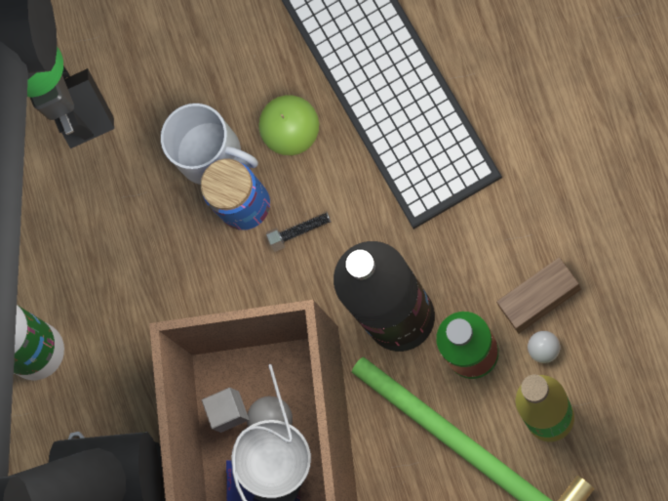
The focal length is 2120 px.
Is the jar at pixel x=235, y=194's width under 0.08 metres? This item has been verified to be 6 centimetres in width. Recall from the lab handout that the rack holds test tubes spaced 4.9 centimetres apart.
Yes
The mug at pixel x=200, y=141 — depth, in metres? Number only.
2.54
